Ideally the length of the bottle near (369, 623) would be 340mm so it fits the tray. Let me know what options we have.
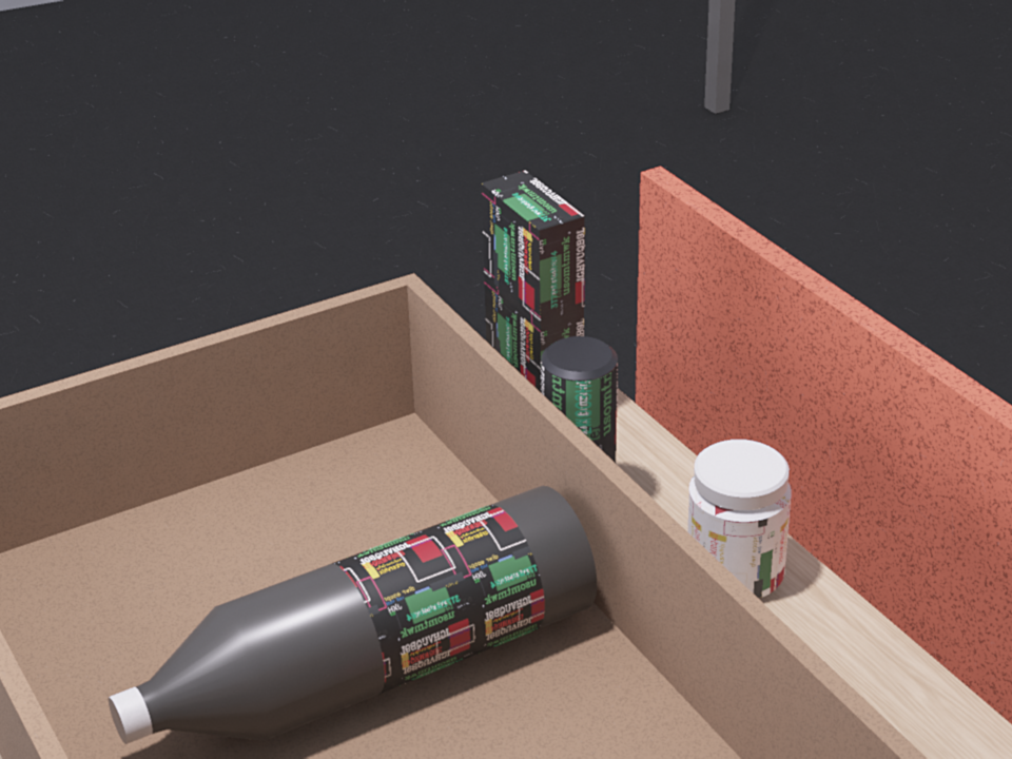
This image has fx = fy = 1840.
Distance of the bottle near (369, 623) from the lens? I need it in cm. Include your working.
True size: about 31.6 cm
Edge pixels: (114, 720), (589, 542)
Apparent size = sqrt((589 - 114)^2 + (720 - 542)^2) = 507 px
Distance from the camera = focal length * true size / apparent size = 1840 * 31.6 / 507 = 114.7 cm
